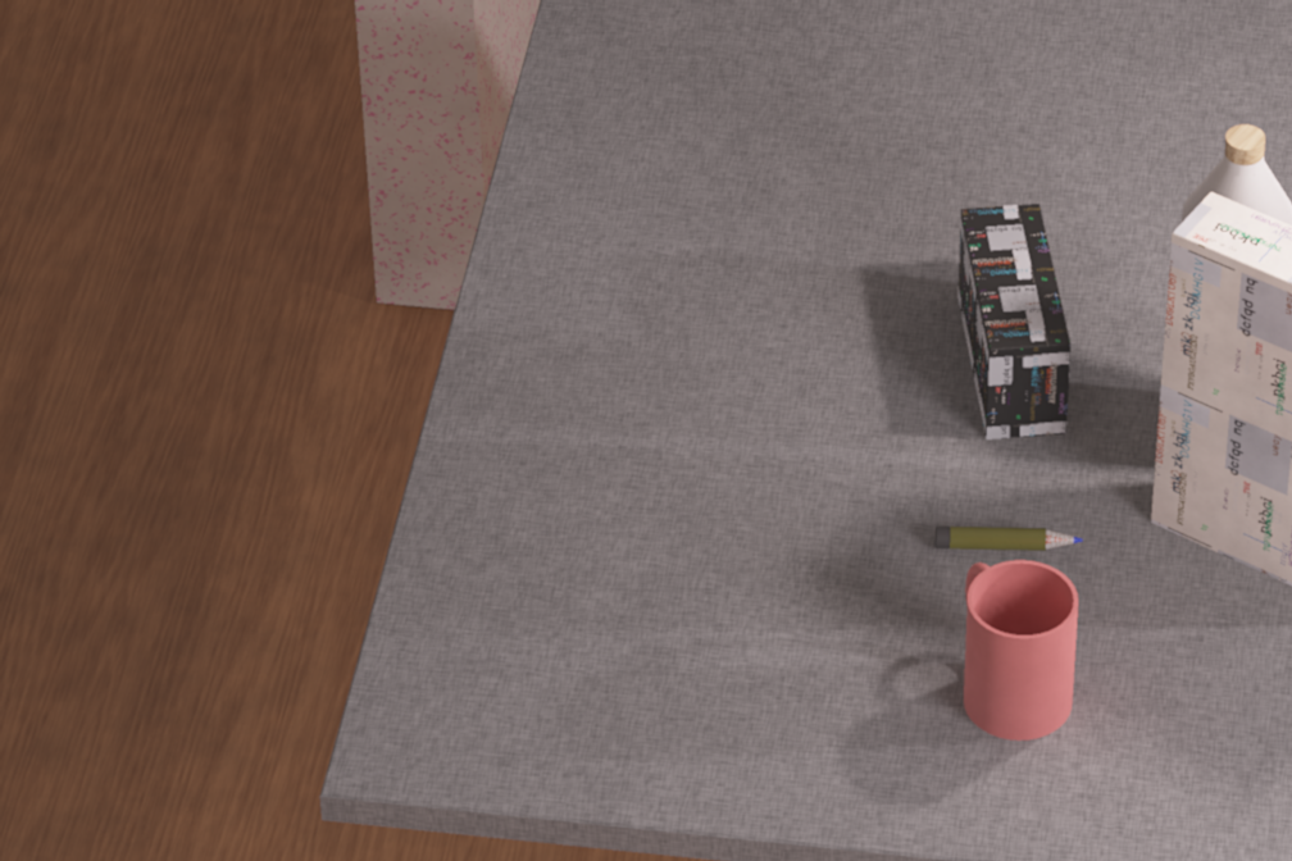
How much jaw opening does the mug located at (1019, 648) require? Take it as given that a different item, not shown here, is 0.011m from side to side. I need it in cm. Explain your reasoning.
Depth ≈ 376.7 cm
Edge pixels: (966, 649), (1075, 651)
Size in pixels = √((1075 - 966)² + (651 - 649)²) = 109 px
Focal length ≈ 5030 px
Real size = depth · size in pixels / focal length = 376.7 · 109 / 5030 = 8.2 cm
